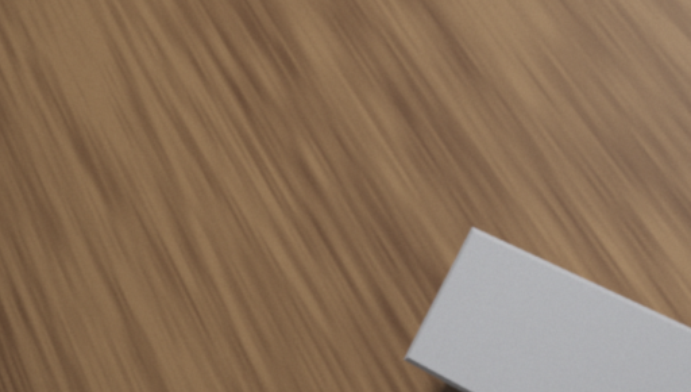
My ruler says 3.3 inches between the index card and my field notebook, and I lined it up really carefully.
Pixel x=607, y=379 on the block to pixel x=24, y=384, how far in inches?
10.2 inches
